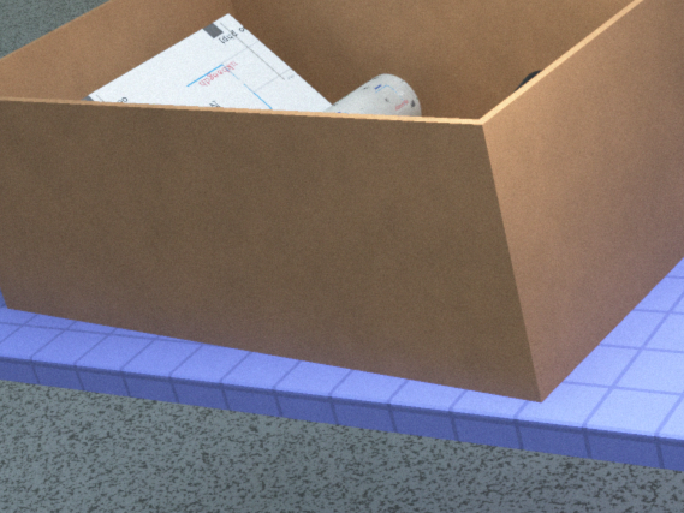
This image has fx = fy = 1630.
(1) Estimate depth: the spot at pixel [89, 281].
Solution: roughly 1448 mm
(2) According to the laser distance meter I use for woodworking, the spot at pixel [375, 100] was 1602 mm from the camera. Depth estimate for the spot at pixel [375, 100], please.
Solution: 1602 mm
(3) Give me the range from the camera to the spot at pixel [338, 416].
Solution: roughly 1311 mm
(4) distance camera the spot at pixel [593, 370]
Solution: roughly 1242 mm
